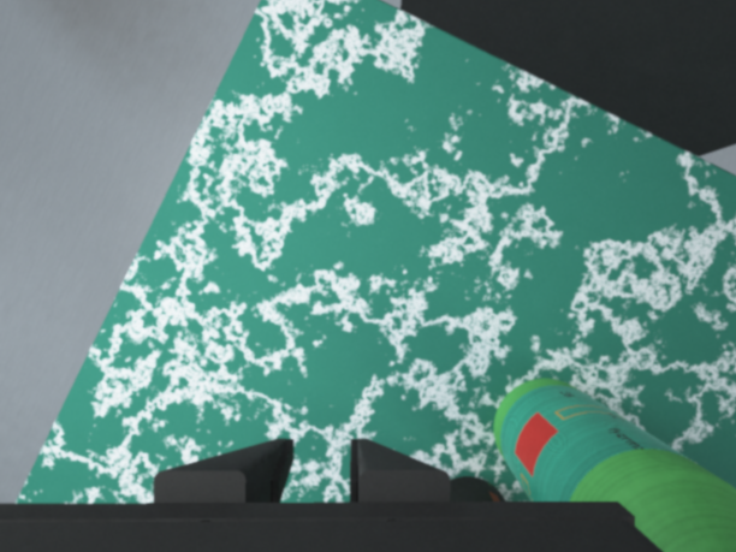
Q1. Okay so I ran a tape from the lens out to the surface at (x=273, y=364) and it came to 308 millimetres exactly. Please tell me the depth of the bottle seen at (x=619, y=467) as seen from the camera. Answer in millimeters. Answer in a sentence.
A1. The depth is 181 mm.

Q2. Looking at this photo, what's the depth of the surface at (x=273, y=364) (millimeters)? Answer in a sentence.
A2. No need to estimate: it's 308 mm.

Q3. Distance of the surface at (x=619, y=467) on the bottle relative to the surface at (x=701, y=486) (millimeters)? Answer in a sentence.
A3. It comes to 28 mm.

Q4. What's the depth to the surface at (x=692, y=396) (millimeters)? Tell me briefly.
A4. 302 mm from the camera.

